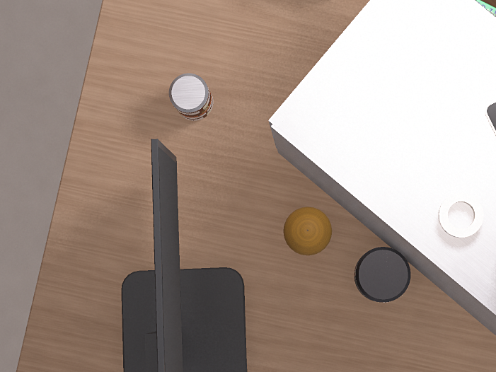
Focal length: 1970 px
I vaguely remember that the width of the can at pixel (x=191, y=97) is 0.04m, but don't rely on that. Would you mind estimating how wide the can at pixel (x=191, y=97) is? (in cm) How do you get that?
Depth ≈ 263.4 cm
Opposite edges: (174, 107), (207, 86)
Apparent size = √((207 − 174)² + (107 − 86)²) = 39 px
True size = depth × apparent size ÷ focal length = 263.4 × 39 ÷ 1970 = 5.2 cm
